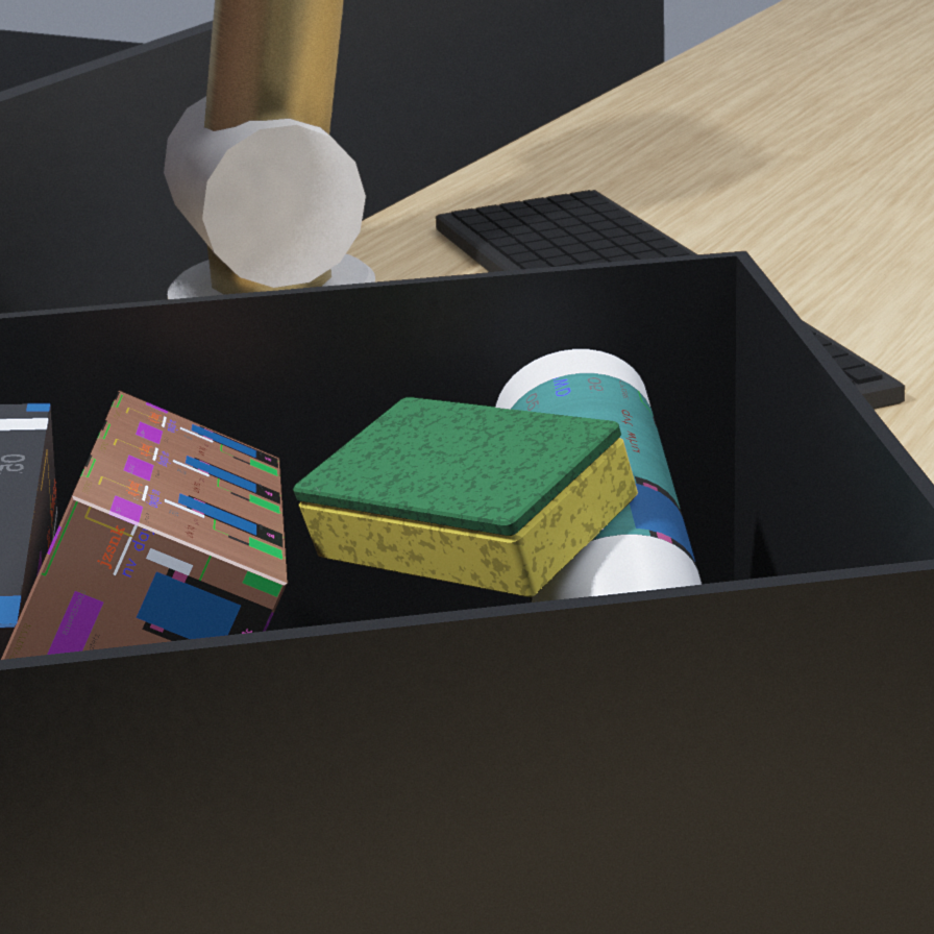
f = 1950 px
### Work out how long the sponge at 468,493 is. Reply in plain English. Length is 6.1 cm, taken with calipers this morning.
6.1 cm.

